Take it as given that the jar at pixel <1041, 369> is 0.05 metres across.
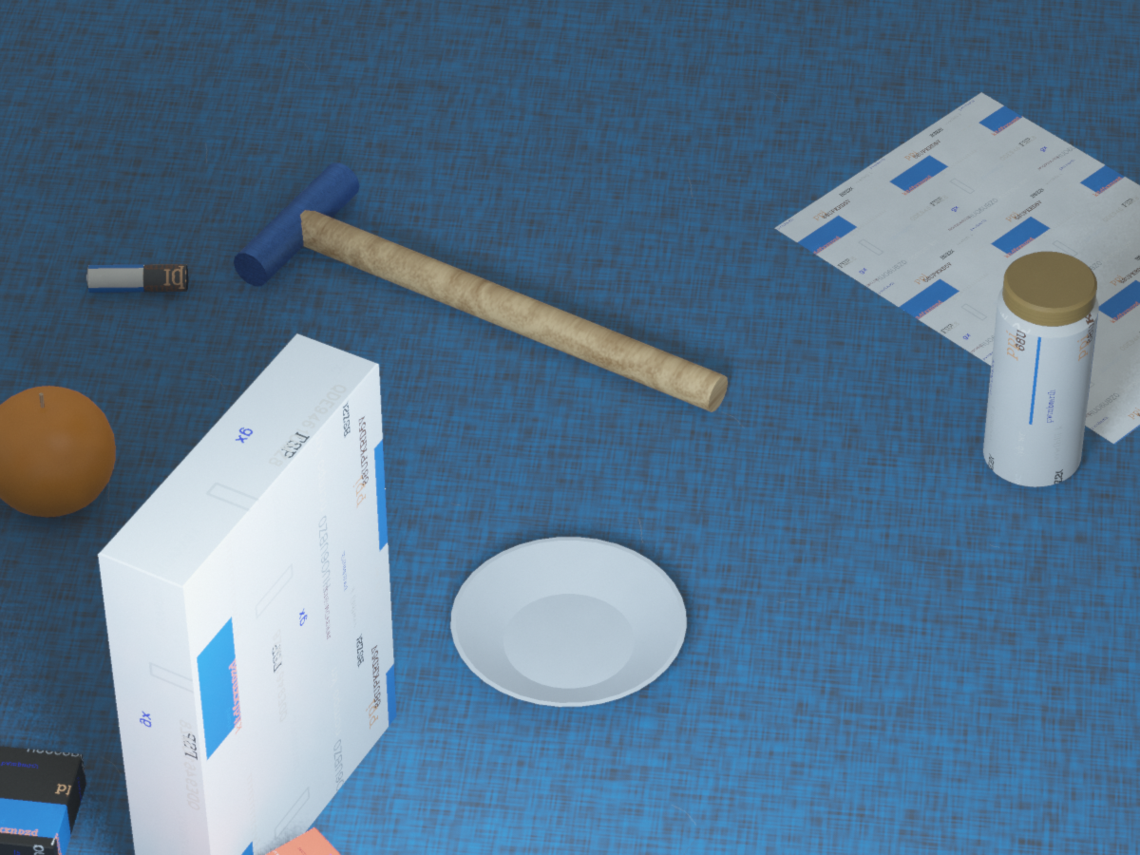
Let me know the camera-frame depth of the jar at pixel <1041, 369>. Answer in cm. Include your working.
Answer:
Real span: about 5.0 cm (your figure)
Edges: (992, 363), (1089, 374)
Apparent span = sqrt((1089 - 992)^2 + (374 - 363)^2) = 98 px
Focal length: about 3880 px
Depth = focal length * real span / apparent span = 3880 * 5.0 / 98 = 198.0 cm
